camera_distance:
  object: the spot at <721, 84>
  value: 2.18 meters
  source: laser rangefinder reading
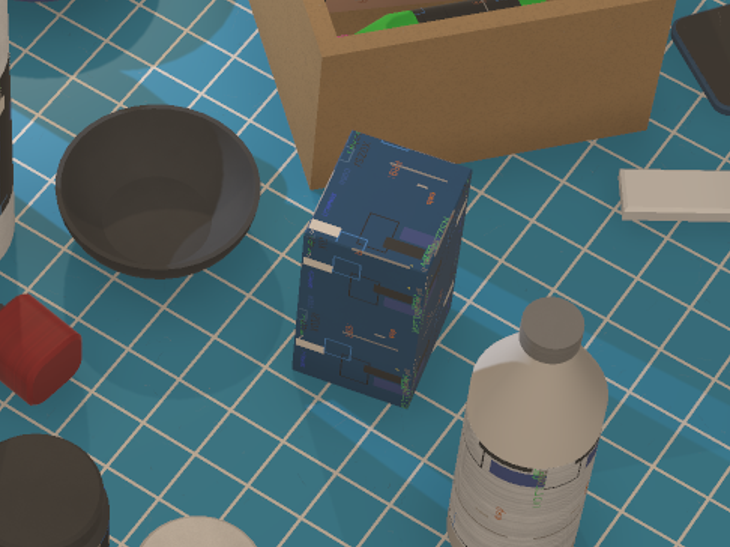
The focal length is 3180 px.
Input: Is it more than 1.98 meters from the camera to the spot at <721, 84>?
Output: yes
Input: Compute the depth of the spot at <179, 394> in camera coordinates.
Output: 2.02 meters
